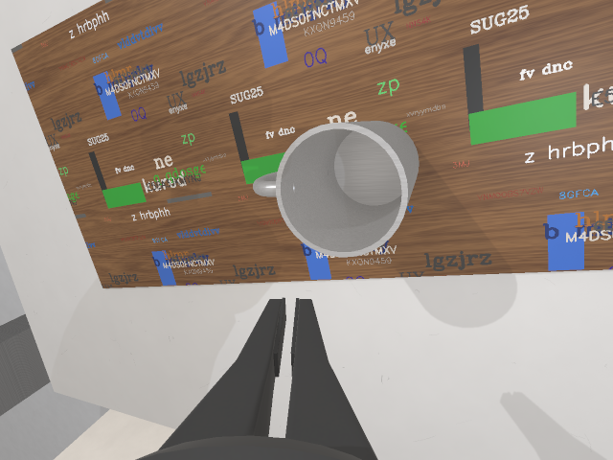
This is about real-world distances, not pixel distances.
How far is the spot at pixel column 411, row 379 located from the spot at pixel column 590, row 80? 28.3 cm or so.
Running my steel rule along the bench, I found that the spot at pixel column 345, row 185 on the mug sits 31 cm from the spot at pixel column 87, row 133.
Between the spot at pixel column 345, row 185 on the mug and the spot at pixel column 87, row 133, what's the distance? According to the information above, 31 cm.
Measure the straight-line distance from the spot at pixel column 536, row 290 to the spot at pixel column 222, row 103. It comes to 31.8 cm.
